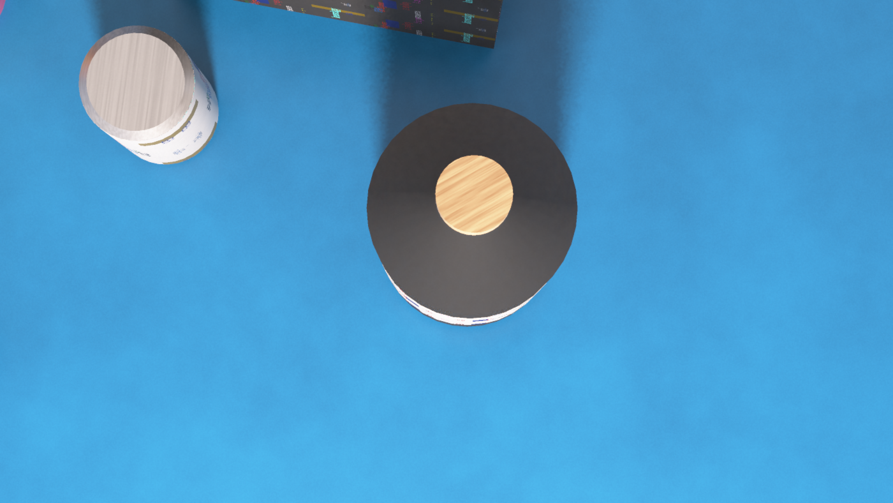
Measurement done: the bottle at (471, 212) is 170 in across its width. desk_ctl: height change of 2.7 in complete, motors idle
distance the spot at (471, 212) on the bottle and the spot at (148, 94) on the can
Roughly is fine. Approx. 9 in
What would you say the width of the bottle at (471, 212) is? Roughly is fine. That 170 in doesn't fit this picture. I'd estimate 4 in.
